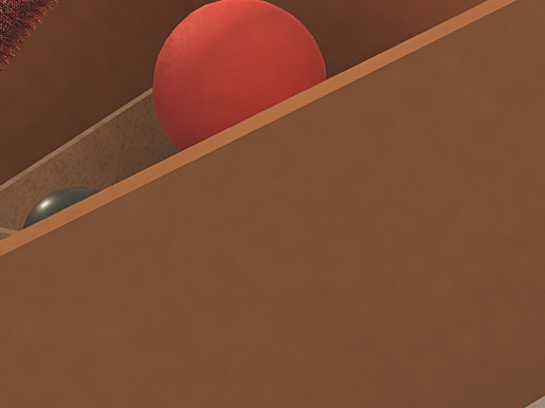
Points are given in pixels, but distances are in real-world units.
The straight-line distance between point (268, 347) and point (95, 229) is 10.4 centimetres.
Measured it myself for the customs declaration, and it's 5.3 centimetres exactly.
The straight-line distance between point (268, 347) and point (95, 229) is 5.3 centimetres.
